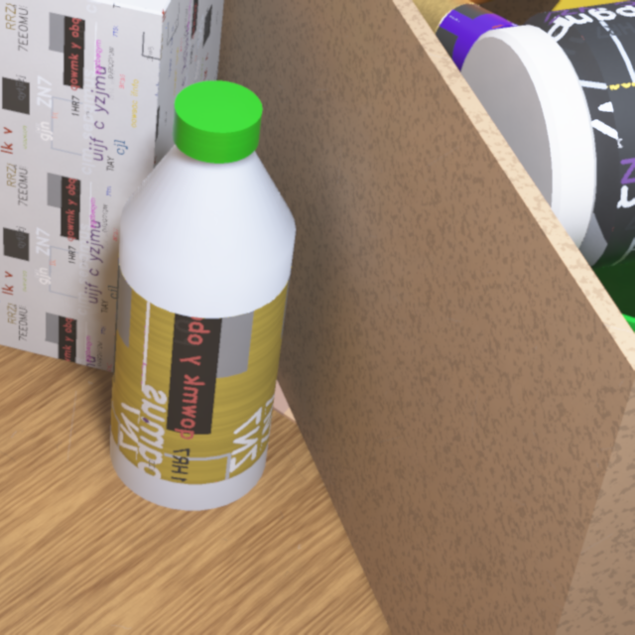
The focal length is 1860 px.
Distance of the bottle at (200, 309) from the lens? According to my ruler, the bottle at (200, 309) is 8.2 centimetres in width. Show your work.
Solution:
Actual size: about 8.2 cm (as stated)
Edges: (117, 290), (285, 299)
Size in pixels = sqrt((285 - 117)^2 + (299 - 290)^2) = 168 px
Depth = focal length * actual size / size in pixels = 1860 * 8.2 / 168 = 90.8 cm
